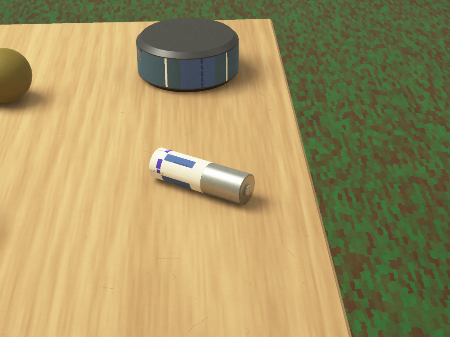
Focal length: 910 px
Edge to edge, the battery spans 2.1 cm.
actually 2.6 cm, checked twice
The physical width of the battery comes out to 2.6 cm.
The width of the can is 10.5 cm.
